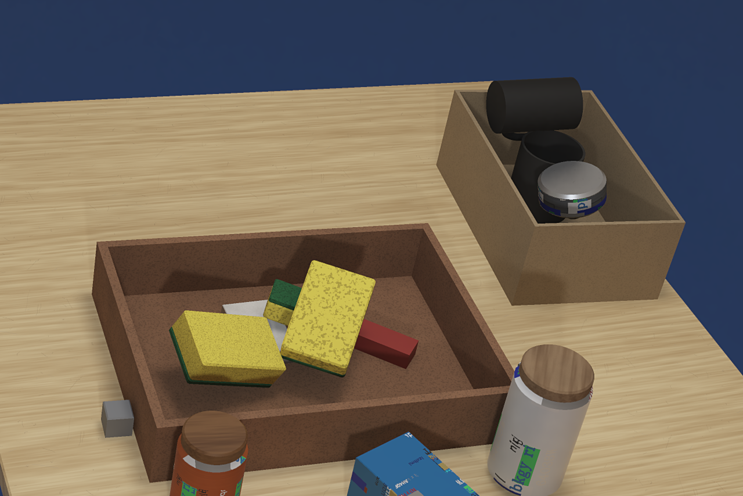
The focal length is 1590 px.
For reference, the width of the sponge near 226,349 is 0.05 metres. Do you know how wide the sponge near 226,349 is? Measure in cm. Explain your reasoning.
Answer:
Actual size = 5.0 cm (your figure)
No estimate is needed, so the answer is 5.0 cm.
